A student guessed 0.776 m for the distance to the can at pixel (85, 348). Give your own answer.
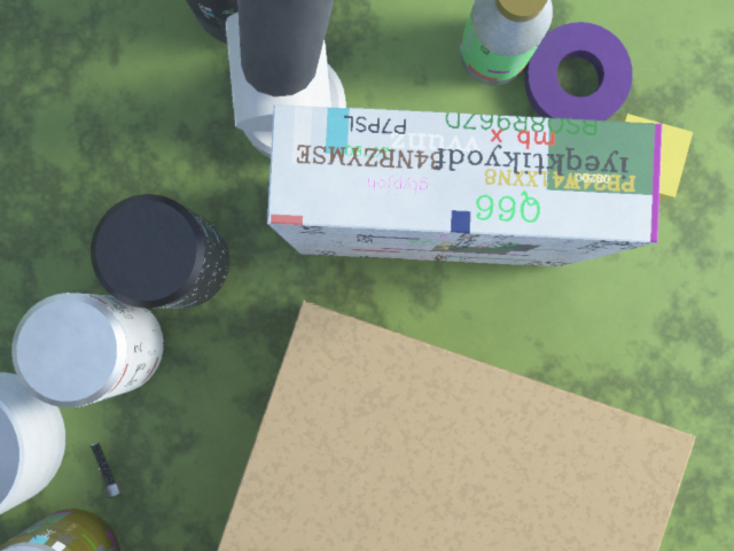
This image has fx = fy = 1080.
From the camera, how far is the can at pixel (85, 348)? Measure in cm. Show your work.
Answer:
Actual span: about 6.2 cm
Opposite edges: (87, 294), (87, 403)
Span in the image = 403 - 294 = 109 px
Depth = focal length * actual span / span in the image = 1080 * 6.2 / 109 = 61.4 cm
